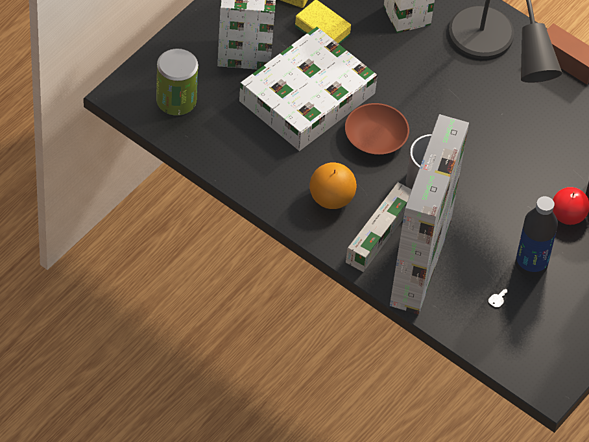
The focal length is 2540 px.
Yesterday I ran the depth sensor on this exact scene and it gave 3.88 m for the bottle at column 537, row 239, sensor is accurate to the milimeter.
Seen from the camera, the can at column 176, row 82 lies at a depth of 4.03 m.
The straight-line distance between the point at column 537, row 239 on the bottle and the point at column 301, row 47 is 0.54 m.
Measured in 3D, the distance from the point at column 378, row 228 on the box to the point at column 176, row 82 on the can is 0.4 m.
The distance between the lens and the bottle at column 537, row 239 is 3.88 m.
